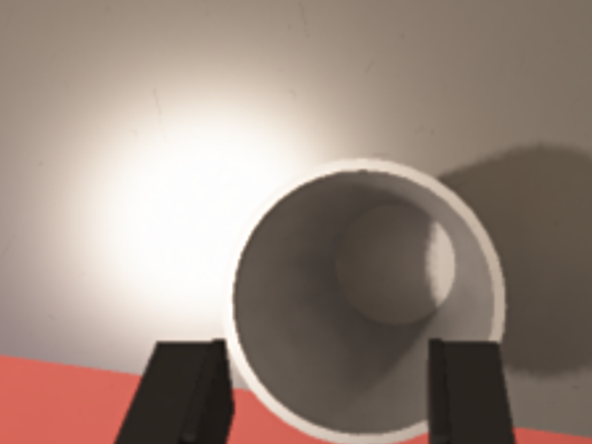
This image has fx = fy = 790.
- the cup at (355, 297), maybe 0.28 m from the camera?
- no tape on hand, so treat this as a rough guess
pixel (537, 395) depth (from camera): 0.32 m
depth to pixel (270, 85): 0.34 m
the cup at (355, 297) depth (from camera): 0.33 m
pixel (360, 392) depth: 0.25 m
